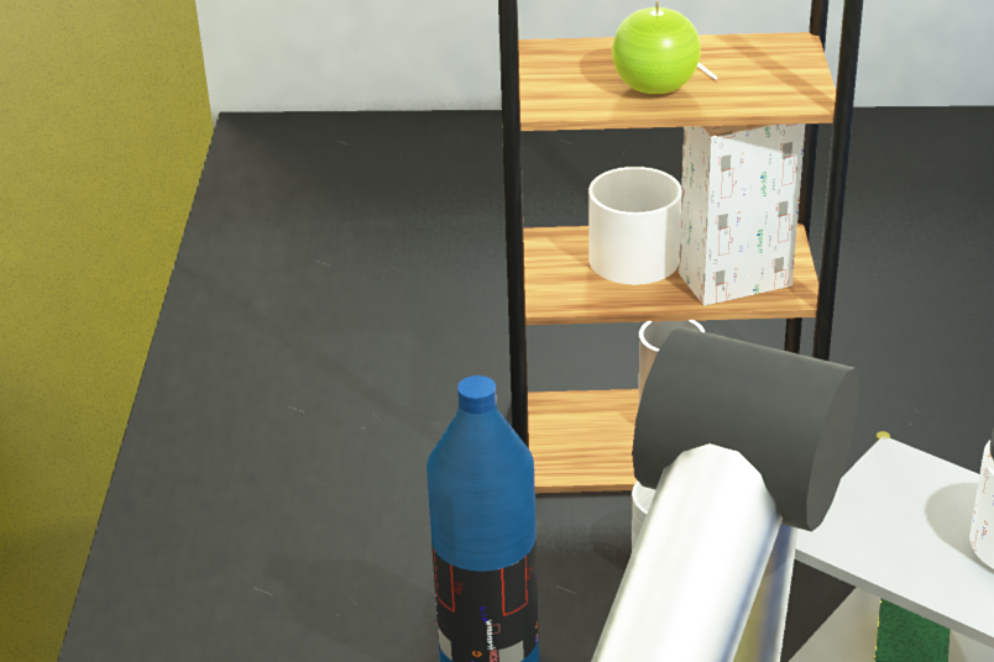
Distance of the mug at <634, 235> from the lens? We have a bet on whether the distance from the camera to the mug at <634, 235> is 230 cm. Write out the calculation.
Physical size ~ 8.4 cm
Endpoints: (589, 225), (679, 225)
Size in pixels = 679 - 589 = 90 px
Focal length ~ 1900 px
Distance from the camera = focal length * physical size / size in pixels = 1900 * 8.4 / 90 = 177.3 cm
